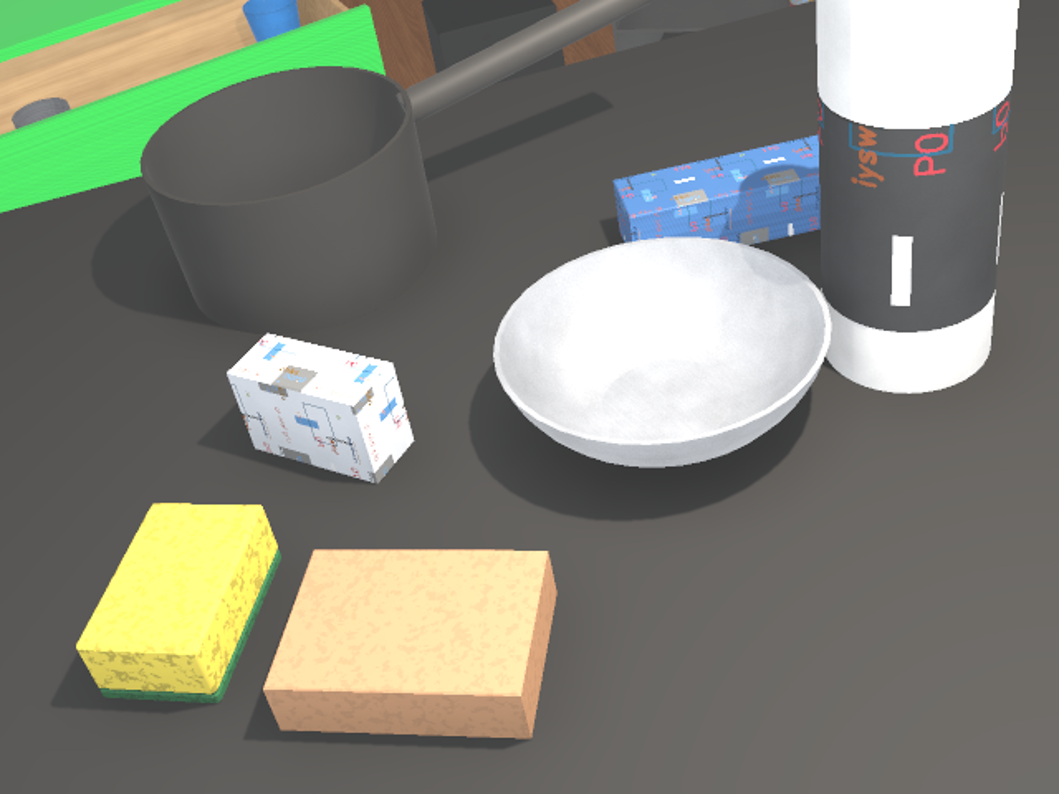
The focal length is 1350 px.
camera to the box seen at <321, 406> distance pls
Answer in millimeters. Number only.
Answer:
689
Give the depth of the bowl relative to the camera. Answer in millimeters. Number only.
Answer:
752
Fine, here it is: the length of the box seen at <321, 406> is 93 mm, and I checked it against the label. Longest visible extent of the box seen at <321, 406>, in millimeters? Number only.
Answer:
93
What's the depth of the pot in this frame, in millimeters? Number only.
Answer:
895
